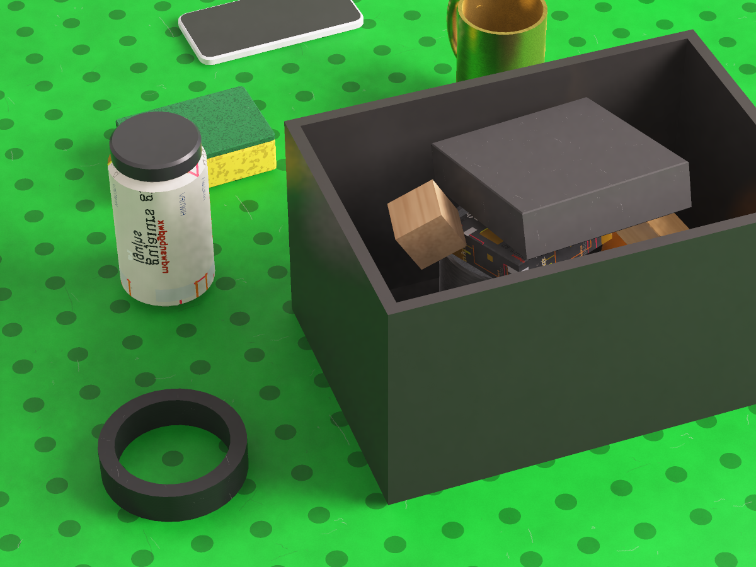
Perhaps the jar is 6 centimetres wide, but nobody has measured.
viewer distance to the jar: 149 centimetres
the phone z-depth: 180 centimetres
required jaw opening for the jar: 7 centimetres
